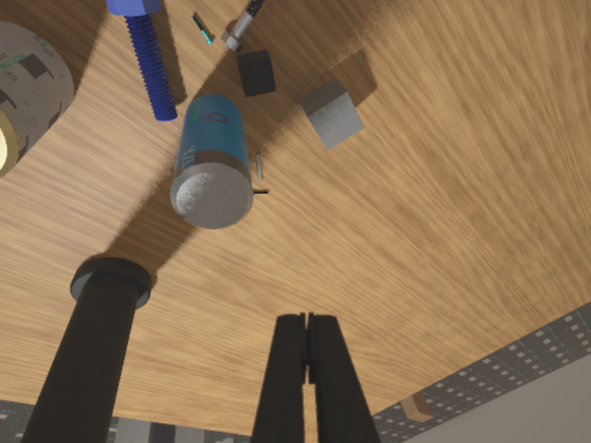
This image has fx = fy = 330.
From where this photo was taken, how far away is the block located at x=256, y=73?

Maybe 10.6 inches.

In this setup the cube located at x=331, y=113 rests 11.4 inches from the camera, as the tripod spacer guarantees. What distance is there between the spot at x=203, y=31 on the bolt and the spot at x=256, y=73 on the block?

2.1 inches

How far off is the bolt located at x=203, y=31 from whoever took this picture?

The camera is 10.4 inches from the bolt located at x=203, y=31.

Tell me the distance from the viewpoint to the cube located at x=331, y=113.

Depth: 11.4 inches.

